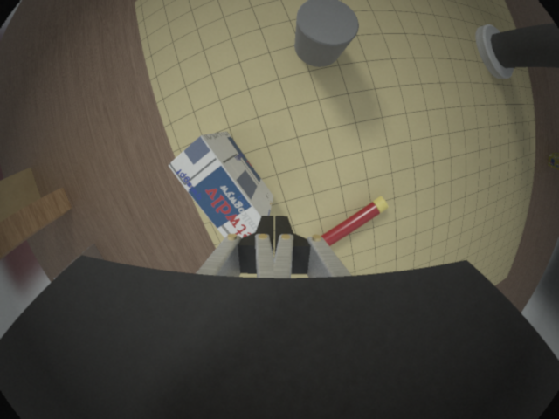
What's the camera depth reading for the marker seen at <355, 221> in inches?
9.1 in.

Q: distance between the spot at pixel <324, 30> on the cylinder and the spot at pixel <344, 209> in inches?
7.6 in.

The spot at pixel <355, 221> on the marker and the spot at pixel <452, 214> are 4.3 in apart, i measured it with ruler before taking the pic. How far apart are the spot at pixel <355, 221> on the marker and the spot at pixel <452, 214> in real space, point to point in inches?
4.3 in.

